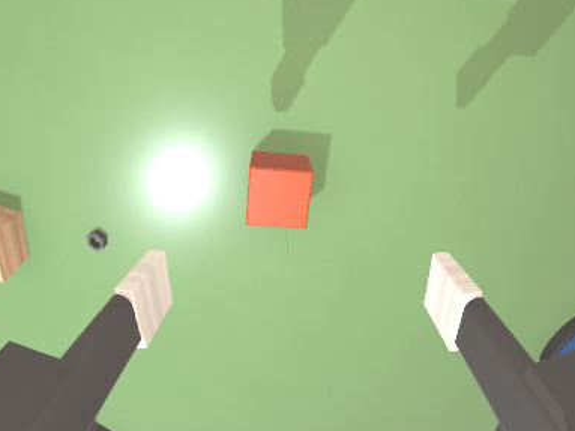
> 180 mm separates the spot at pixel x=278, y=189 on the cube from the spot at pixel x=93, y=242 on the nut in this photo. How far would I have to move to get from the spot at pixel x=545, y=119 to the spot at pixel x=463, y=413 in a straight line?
I get 458 mm.
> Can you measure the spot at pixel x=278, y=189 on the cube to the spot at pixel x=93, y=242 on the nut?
Based on your figure, 180 mm.
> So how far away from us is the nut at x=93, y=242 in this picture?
The camera is 276 mm from the nut at x=93, y=242.
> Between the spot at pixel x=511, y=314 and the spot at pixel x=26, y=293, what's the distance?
562 mm
